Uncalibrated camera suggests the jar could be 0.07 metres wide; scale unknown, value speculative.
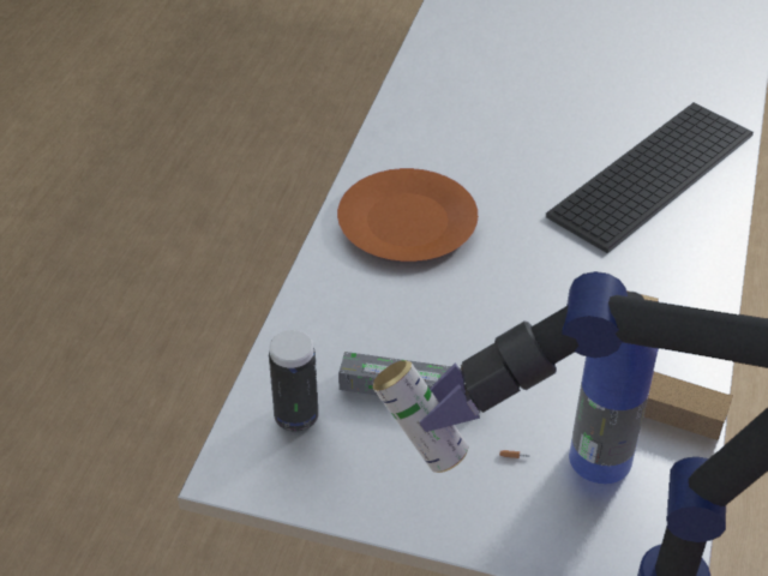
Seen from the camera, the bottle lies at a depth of 1.6 metres.
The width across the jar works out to 0.06 metres.
